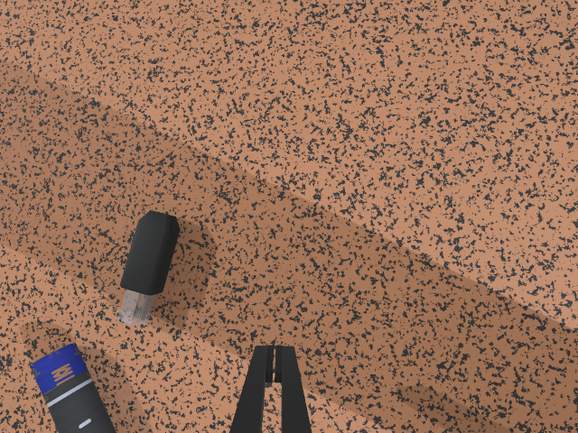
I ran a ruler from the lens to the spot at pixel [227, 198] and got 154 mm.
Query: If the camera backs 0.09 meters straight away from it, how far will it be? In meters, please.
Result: 0.244 meters.
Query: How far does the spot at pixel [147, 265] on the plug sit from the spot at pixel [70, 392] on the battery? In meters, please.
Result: ~0.064 meters.
